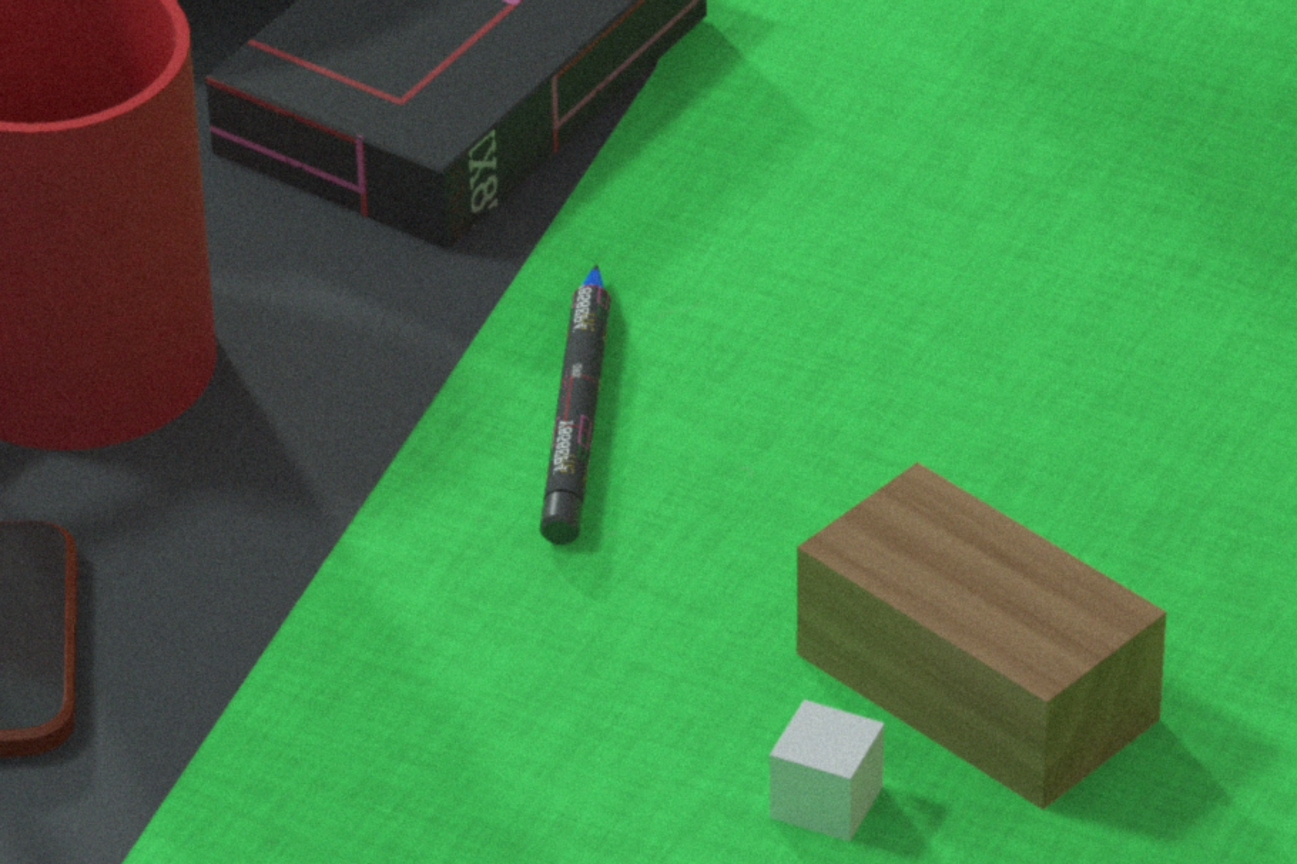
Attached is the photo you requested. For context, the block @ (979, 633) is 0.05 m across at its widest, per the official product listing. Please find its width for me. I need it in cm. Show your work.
Physical size = 5.0 cm (your figure)
So the width is 5.0 cm.
